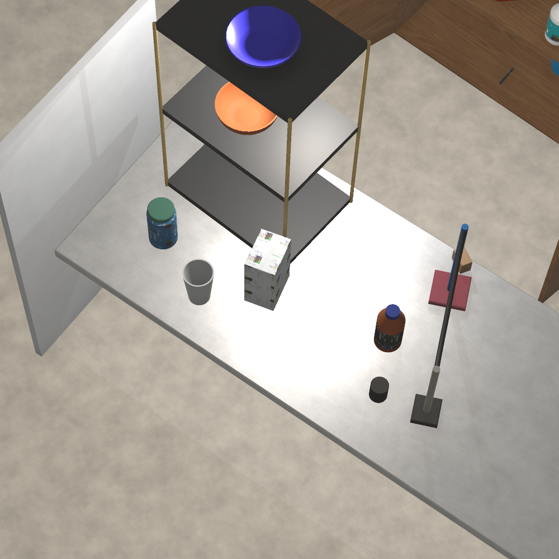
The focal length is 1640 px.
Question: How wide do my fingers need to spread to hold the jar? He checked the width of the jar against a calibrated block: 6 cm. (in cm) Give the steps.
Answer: True span ≈ 6.0 cm (as stated)
Answer: 6.0 cm
